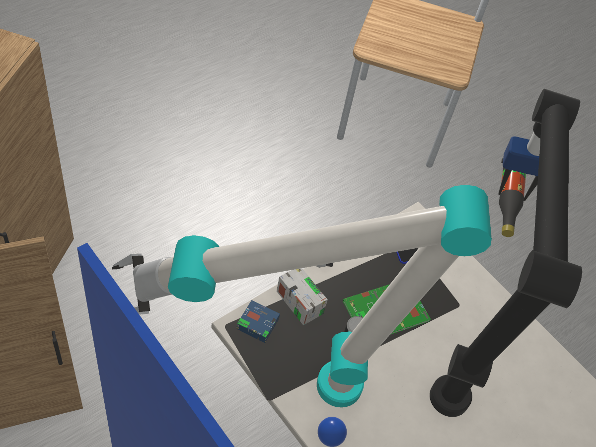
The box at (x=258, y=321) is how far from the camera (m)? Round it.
Roughly 2 m.

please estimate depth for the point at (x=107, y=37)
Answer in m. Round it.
Roughly 3.5 m.

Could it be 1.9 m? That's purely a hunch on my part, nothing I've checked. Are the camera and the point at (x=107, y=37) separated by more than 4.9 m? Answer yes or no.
No.

